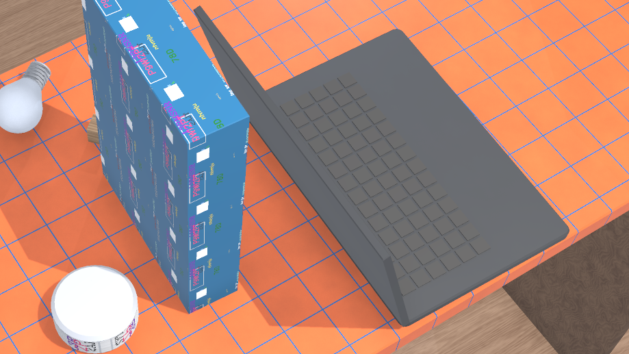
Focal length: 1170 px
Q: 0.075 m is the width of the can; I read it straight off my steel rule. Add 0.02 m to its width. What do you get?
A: That would be 0.095 m.
